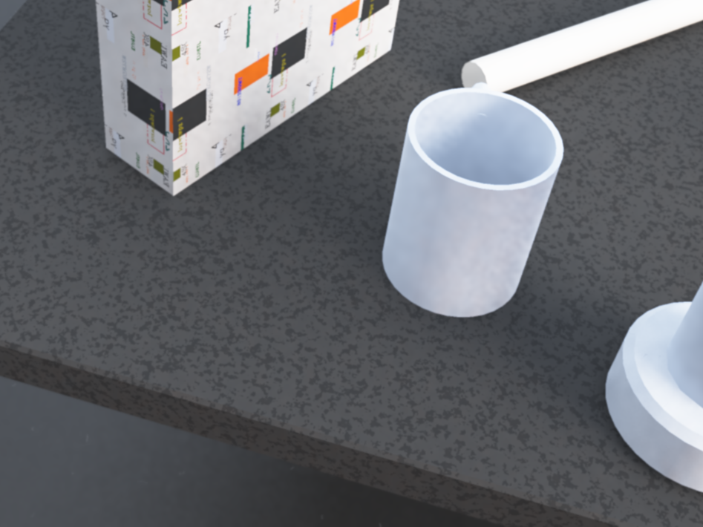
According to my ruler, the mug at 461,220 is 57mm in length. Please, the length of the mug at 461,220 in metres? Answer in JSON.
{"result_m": 0.057}
